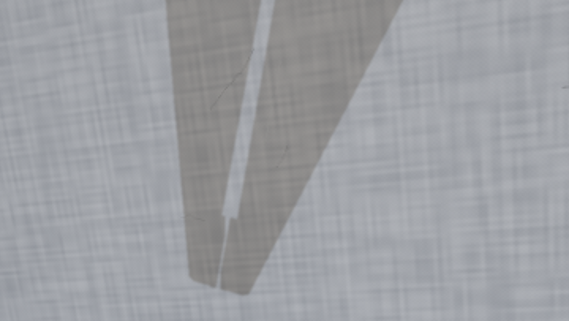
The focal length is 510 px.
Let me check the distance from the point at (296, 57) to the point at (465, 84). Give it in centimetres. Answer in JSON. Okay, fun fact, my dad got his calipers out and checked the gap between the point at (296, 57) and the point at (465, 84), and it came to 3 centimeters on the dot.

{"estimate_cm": 3}

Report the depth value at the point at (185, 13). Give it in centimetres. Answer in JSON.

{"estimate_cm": 9.8}

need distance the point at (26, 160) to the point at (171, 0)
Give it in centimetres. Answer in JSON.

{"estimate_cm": 4.6}

